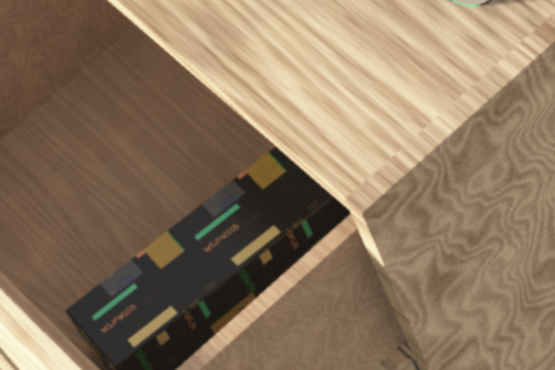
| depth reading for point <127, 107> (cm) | 156 |
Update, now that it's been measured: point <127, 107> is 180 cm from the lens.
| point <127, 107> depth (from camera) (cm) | 180 |
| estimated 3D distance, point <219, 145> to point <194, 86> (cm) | 5 |
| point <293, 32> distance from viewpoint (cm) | 160 |
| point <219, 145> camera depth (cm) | 177 |
